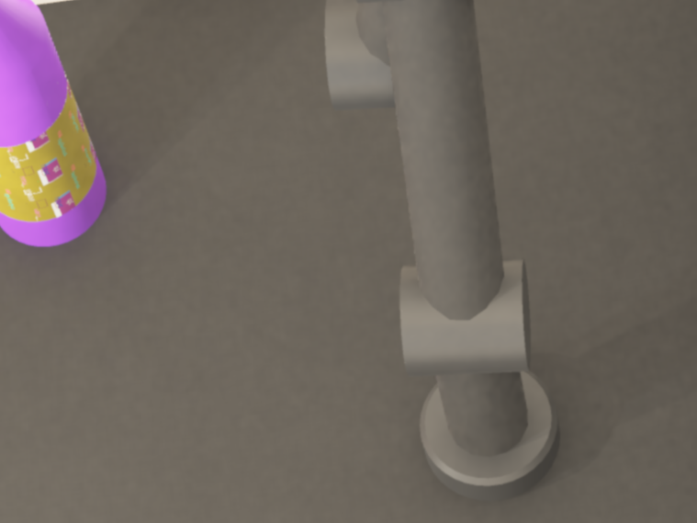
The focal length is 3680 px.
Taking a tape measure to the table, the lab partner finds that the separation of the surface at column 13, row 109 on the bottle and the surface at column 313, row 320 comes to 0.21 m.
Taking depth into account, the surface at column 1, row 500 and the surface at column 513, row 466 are 0.28 m apart.
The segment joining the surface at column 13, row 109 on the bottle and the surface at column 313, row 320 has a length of 0.21 m.
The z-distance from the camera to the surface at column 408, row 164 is 1.74 m.
